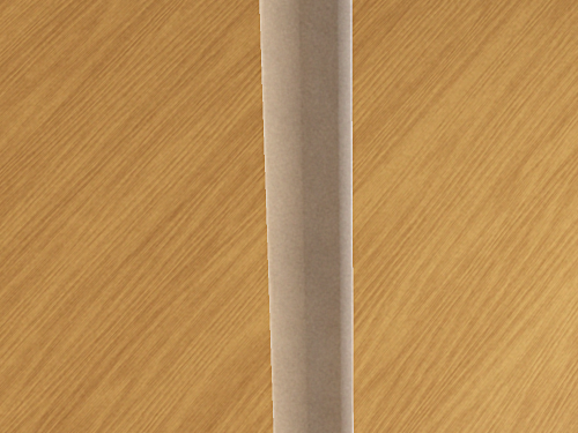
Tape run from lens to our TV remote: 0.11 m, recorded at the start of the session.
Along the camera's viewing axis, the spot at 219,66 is 1.79 m out.
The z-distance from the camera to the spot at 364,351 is 1.595 m.
